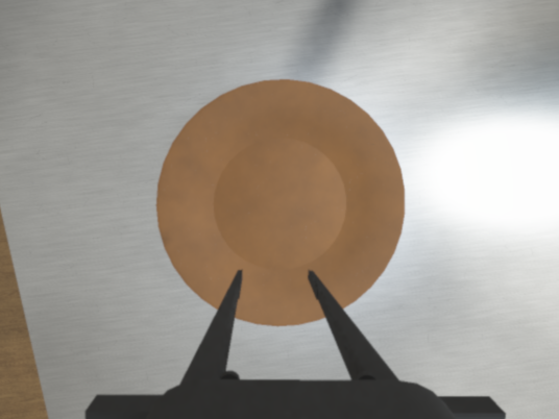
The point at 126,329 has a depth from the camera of 287 mm.
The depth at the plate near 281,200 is 274 mm.
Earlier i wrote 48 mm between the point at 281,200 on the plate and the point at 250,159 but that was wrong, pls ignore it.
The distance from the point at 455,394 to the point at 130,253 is 399 mm.
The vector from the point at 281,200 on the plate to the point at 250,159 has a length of 52 mm.
